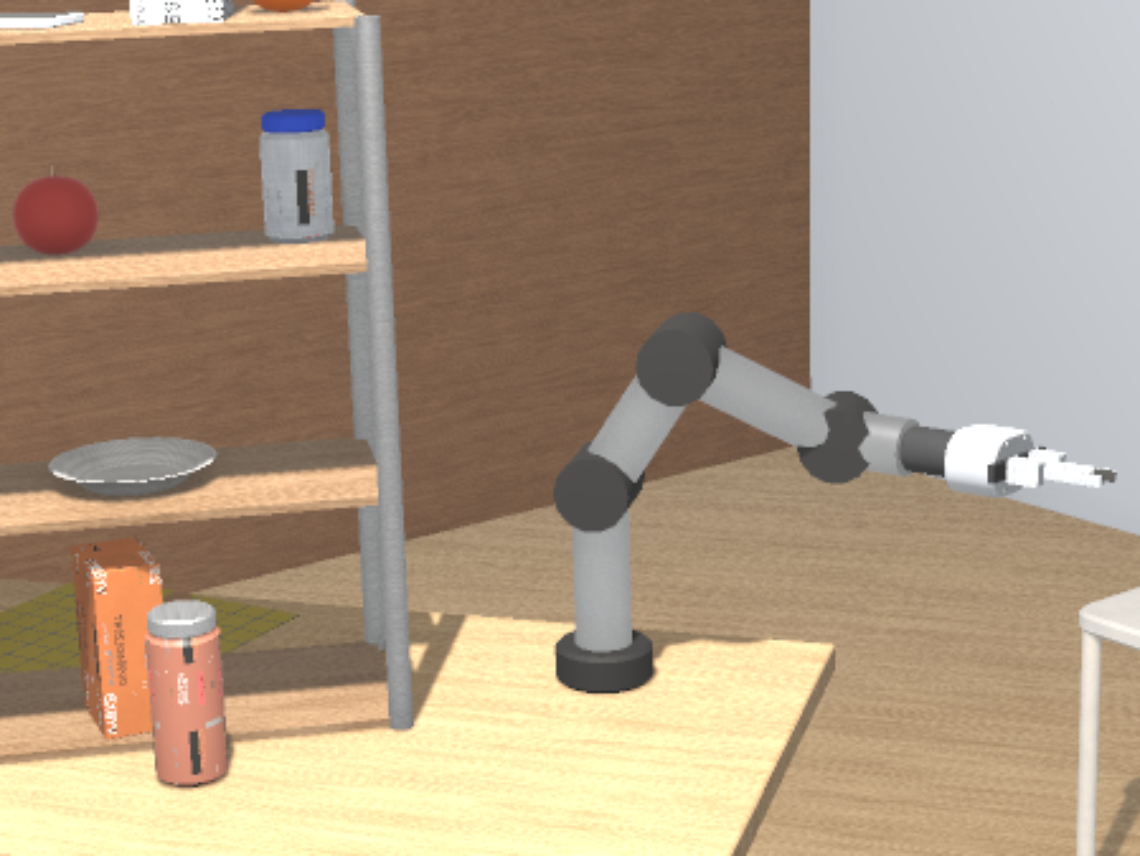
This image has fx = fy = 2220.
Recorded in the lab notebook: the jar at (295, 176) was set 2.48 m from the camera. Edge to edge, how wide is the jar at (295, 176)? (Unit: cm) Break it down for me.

Distance = 248.0 cm (given)
Edges: (262, 178), (327, 174)
Apparent span = √((327 - 262)² + (178 - 174)²) = 65 px
True span = distance × apparent span / focal length = 248.0 × 65 / 2220 = 7.3 cm
